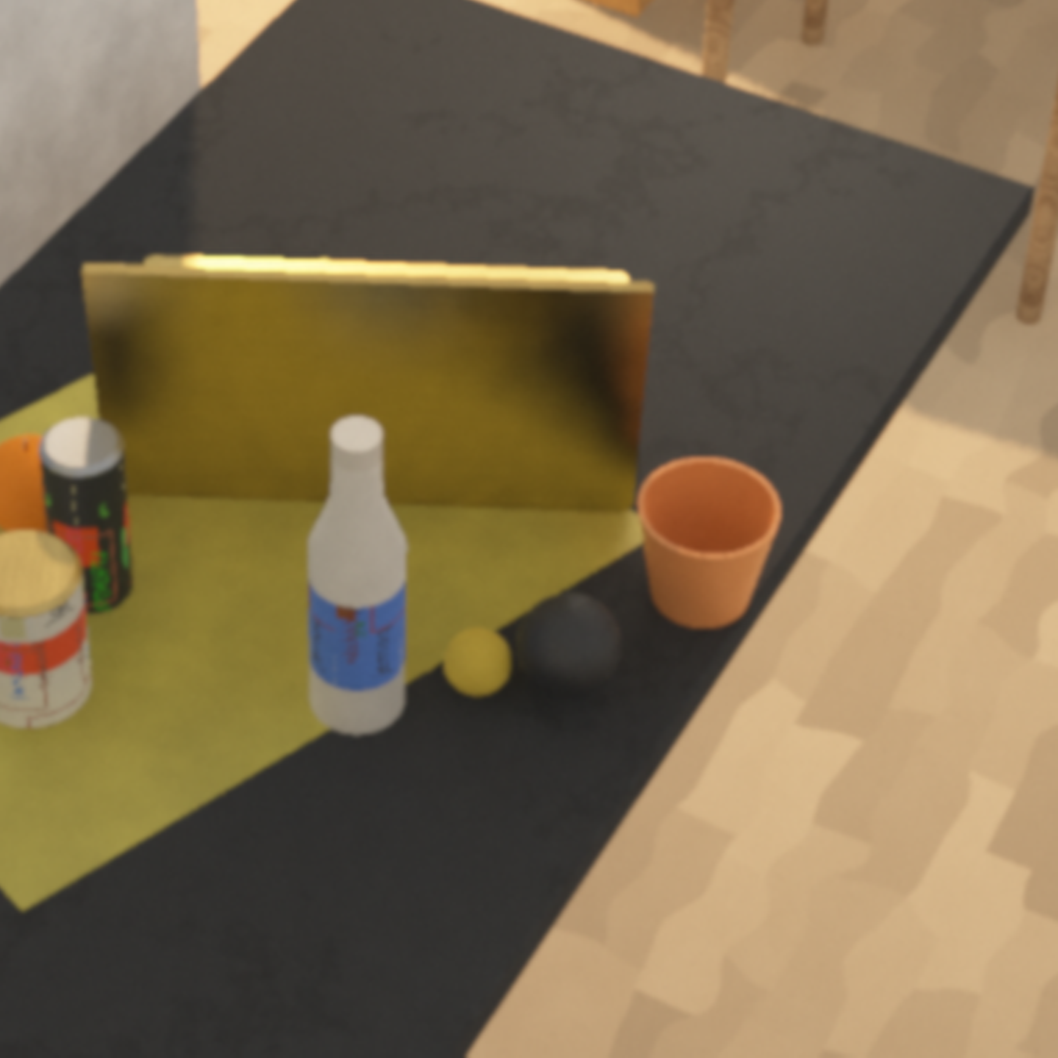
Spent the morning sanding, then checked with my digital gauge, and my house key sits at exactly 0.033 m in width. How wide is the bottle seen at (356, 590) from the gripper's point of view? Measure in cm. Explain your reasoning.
Distance from the camera ≈ 193.2 cm
Opposite edges: (309, 574), (404, 574)
Span in pixels = 404 − 309 = 95 px
Focal length ≈ 3200 px
Actual span = distance from the camera × span in pixels ÷ focal length = 193.2 × 95 ÷ 3200 = 5.7 cm
